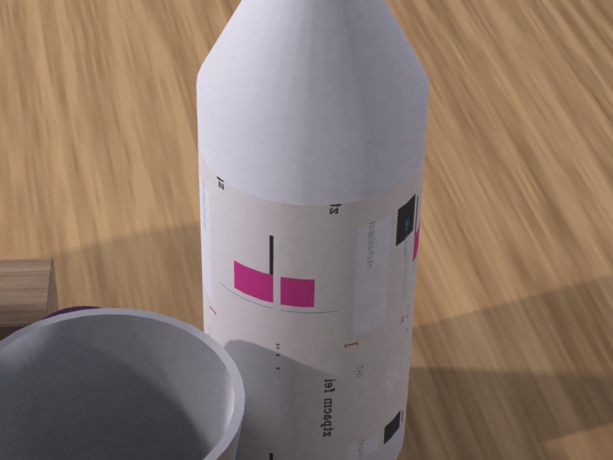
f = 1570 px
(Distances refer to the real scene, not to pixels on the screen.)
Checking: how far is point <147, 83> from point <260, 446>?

around 27 centimetres

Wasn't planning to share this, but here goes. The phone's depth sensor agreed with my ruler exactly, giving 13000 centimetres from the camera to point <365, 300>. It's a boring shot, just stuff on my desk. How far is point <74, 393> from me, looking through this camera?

around 48.6 centimetres

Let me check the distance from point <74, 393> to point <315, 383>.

around 7.6 centimetres

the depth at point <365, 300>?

I think there's been a mix-up: it looks like 48.3 centimetres, not 13000 centimetres.

